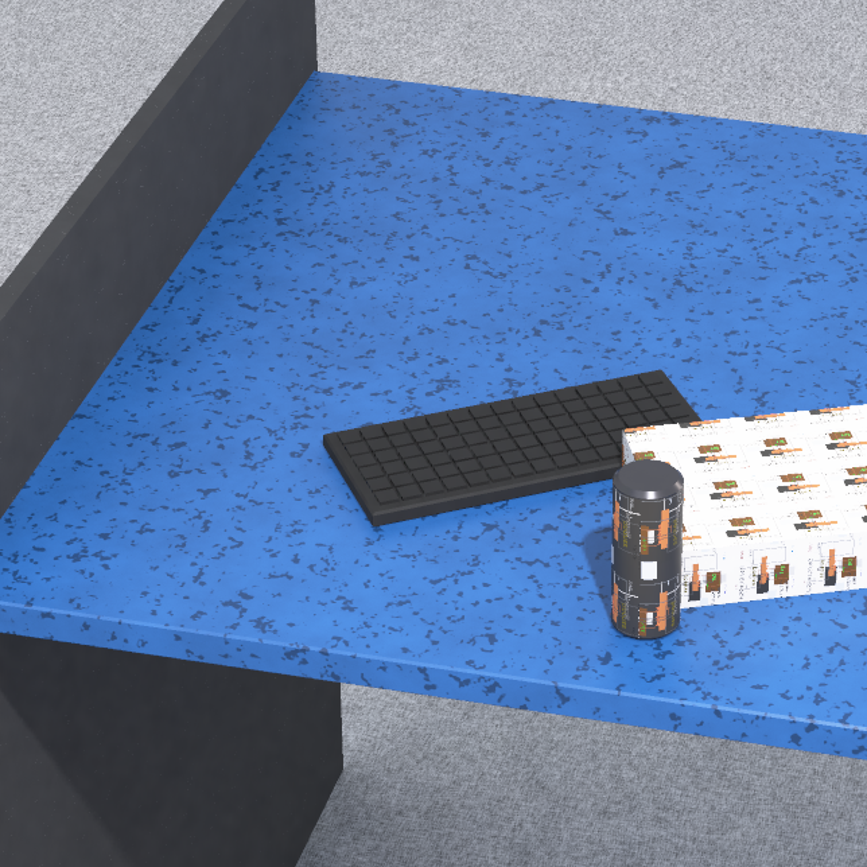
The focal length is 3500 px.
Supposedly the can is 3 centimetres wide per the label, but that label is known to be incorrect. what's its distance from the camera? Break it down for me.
Actual span ~ 5.2 cm
Endpoints: (611, 549), (681, 550)
Apparent span = sqrt((681 - 611)**2 + (550 - 549)**2) = 70 px
Distance from the camera = focal length * actual span / apparent span = 3500 * 5.2 / 70 = 260.0 cm
